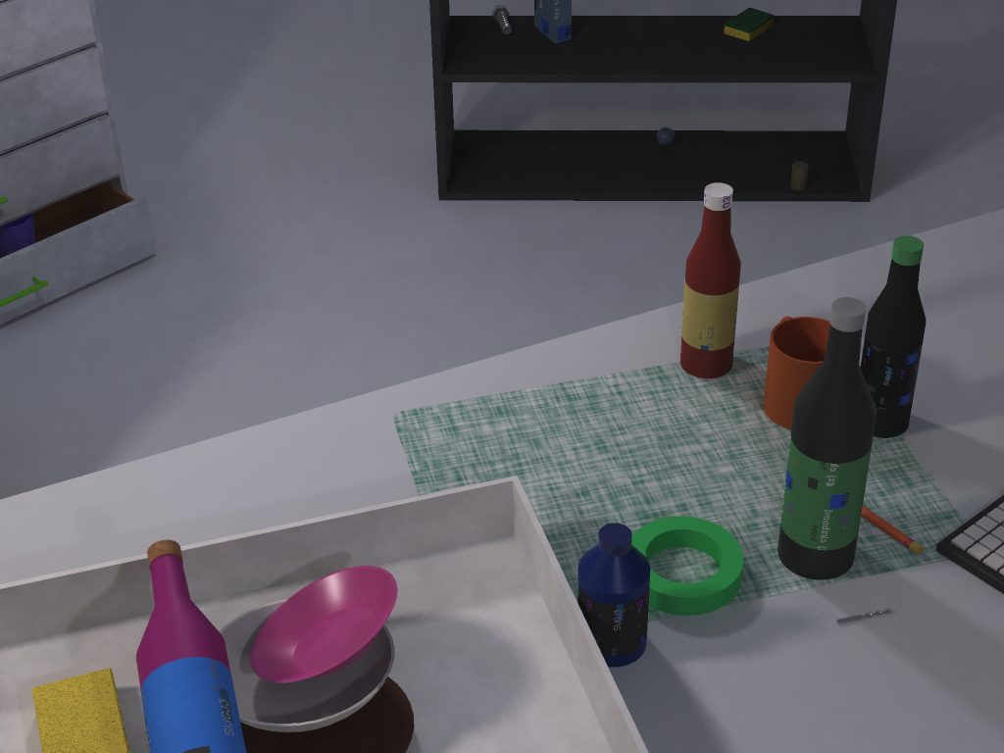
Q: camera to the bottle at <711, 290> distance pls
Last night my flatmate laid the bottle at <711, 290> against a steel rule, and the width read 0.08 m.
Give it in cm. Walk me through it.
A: Actual span = 8.0 cm (your figure)
Endpoints: (685, 278), (738, 282)
Apparent span = √((738 - 685)² + (282 - 278)²) = 53 px
Focal length ≈ 1670 px
Depth = focal length · actual span / apparent span = 1670 · 8.0 / 53 = 252.1 cm
